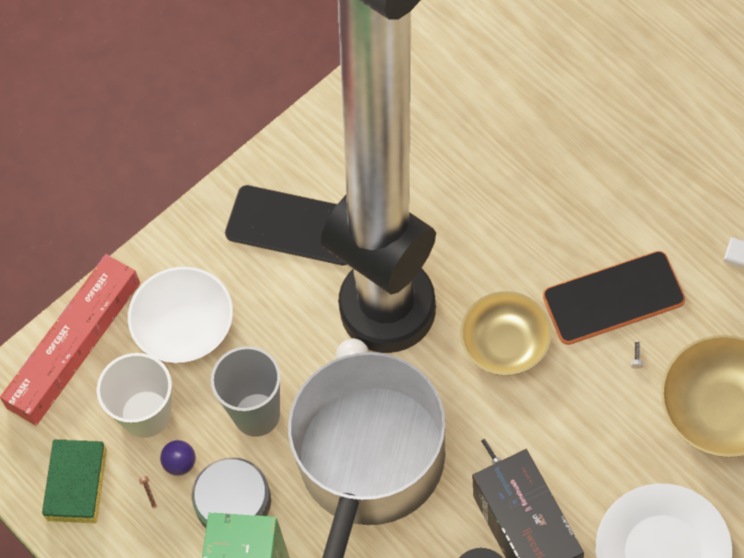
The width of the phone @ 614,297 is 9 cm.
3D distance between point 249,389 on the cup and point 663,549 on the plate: 62 cm
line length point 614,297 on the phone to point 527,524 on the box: 40 cm
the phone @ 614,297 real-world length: 19 cm
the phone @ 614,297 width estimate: 9 cm
